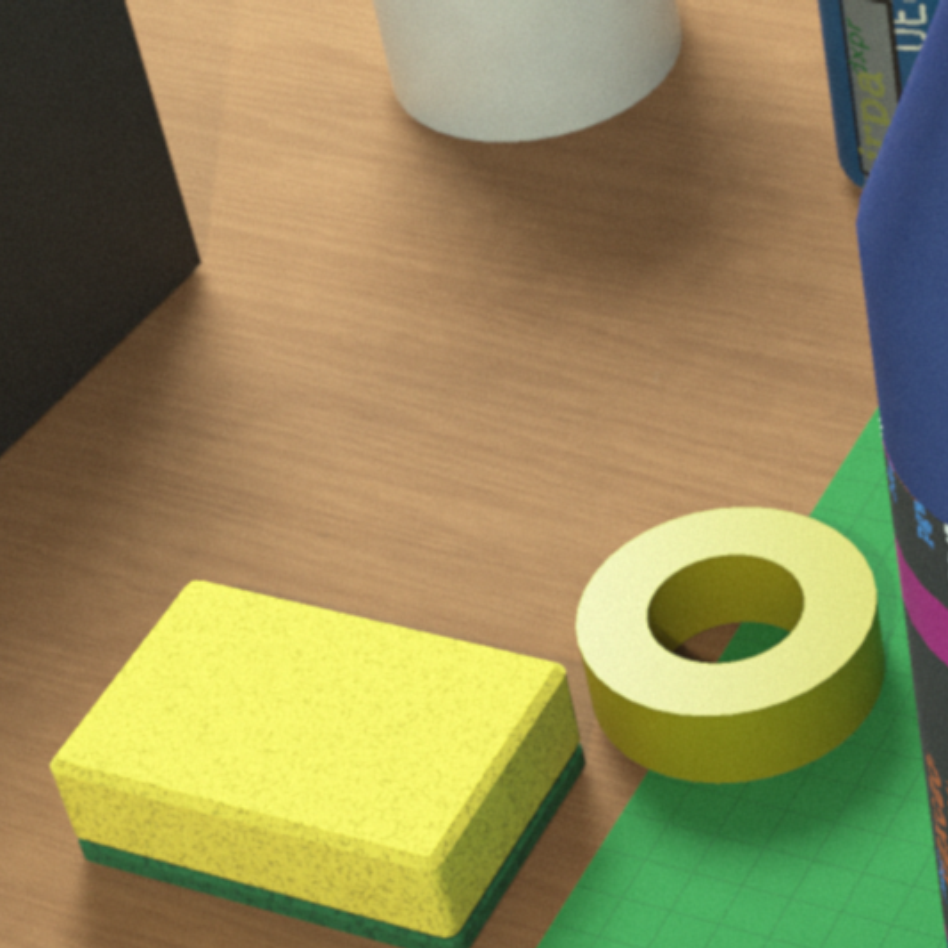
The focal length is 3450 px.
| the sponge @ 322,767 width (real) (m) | 0.06 |
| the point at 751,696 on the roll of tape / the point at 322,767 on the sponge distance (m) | 0.08 |
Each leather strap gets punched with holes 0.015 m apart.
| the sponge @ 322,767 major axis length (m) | 0.09 |
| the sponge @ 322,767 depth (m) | 0.66 |
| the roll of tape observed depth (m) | 0.67 |
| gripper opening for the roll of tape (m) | 0.06 |
